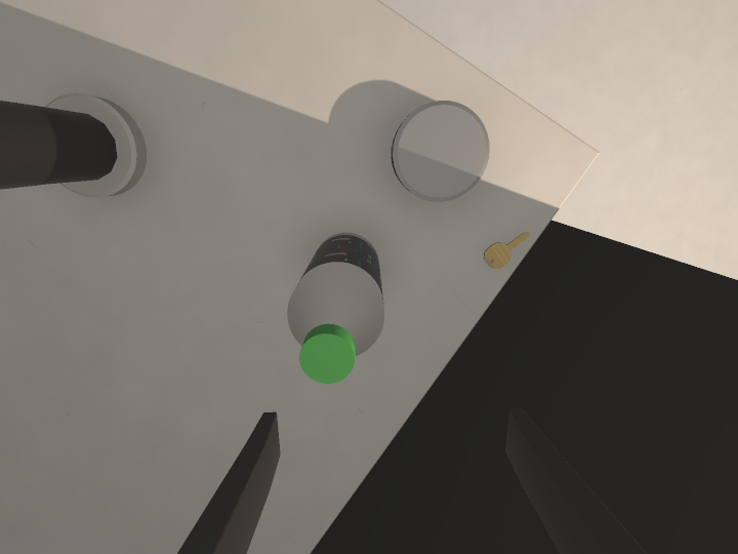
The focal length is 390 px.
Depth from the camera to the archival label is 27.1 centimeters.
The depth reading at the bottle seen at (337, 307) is 23.8 centimeters.
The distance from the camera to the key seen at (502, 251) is 39.9 centimeters.
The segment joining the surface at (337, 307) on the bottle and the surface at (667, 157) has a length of 147.9 centimeters.
